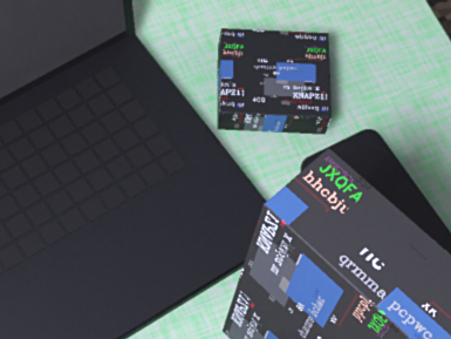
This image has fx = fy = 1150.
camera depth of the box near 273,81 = 93.2 cm.
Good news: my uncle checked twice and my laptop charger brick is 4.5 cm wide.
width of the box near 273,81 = 9 cm.
